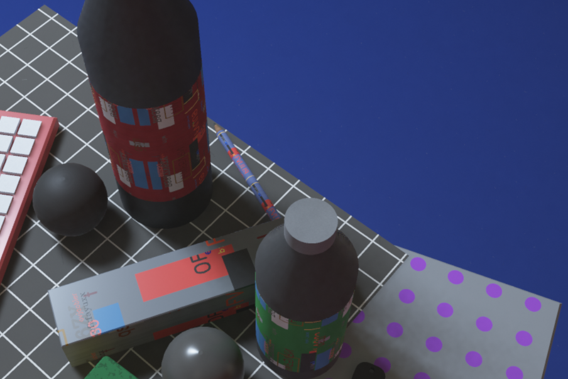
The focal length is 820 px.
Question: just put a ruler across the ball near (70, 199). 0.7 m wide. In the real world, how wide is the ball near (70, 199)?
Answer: About 0.055 m, going by the photo. Is 0.7 m a typo?

